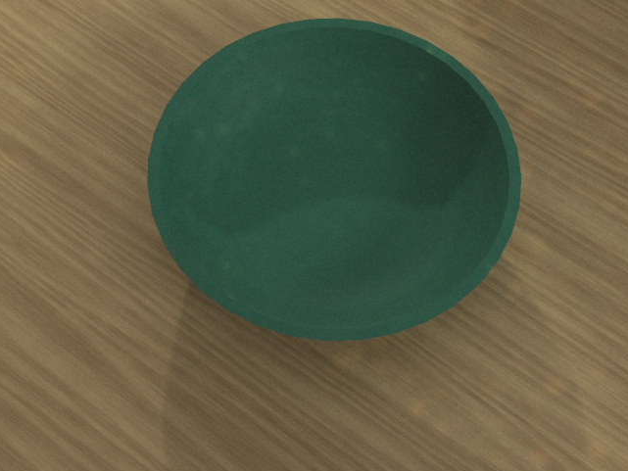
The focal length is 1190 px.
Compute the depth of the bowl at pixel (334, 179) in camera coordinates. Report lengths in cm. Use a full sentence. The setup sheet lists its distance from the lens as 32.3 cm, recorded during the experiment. Seen from the camera, the bowl at pixel (334, 179) lies at a depth of 32.3 cm.
